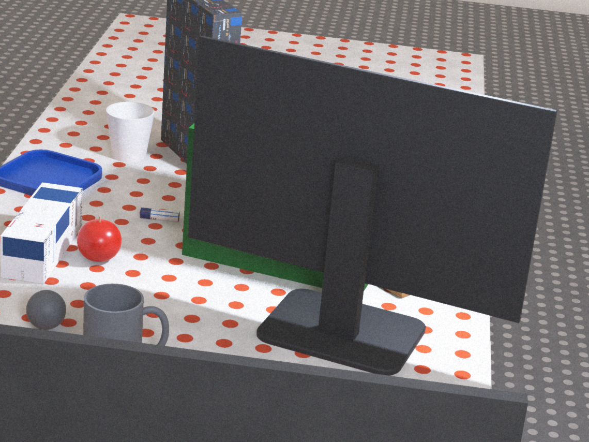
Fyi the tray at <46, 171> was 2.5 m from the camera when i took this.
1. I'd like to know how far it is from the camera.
2.5 m
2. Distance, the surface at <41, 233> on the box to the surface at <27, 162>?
0.43 m
